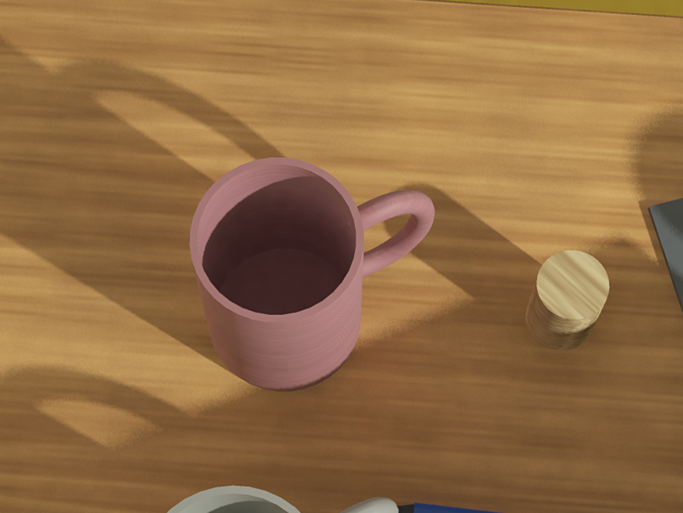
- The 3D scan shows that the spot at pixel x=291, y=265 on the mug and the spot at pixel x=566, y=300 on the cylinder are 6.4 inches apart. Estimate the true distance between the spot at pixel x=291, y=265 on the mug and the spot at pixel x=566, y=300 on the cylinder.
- 6.4 inches.
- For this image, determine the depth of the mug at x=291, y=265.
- 40.6 inches.
